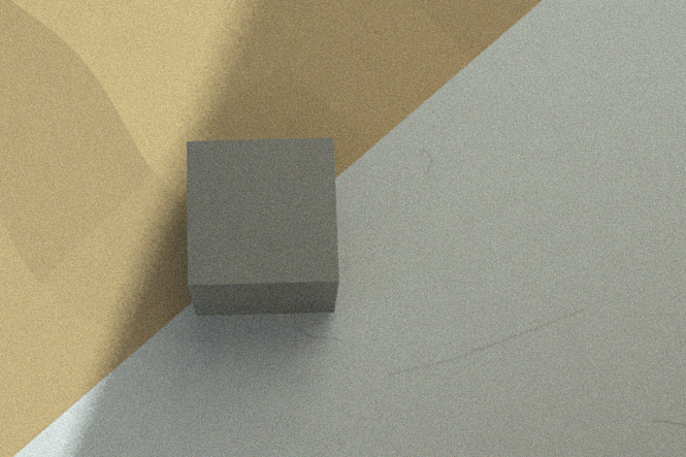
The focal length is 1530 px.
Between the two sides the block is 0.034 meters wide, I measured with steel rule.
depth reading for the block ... 0.35 meters.
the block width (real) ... 0.034 meters.
